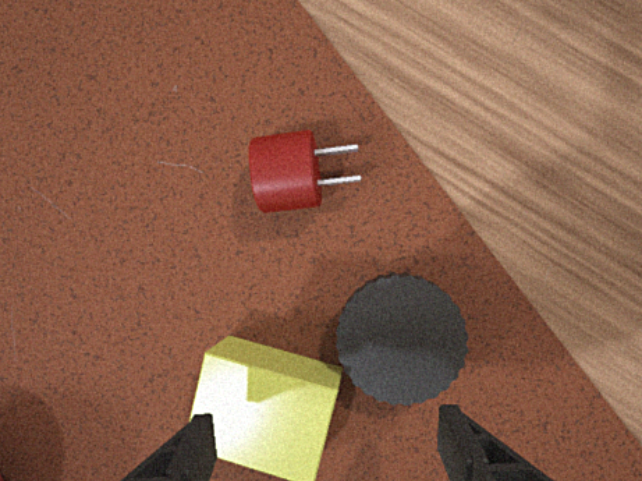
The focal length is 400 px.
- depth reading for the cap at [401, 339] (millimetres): 161
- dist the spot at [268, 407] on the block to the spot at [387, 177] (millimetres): 109
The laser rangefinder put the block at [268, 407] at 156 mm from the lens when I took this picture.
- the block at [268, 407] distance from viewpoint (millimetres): 156
